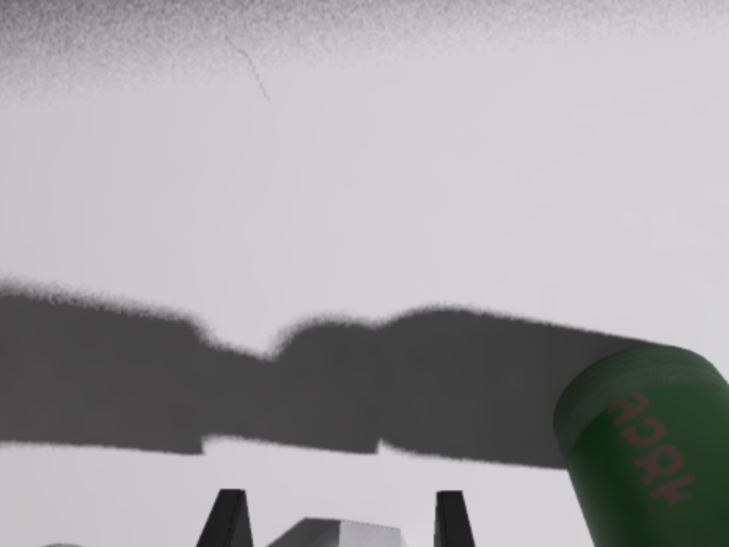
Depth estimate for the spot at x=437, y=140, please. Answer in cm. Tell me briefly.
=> Close to 11.9 centimeters.
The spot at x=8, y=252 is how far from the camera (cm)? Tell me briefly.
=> Roughly 13.5 centimeters from the viewpoint.
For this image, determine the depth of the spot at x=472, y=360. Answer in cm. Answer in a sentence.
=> That's 14.7 centimeters.
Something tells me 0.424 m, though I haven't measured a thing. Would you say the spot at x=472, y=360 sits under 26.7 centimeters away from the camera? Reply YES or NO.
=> YES
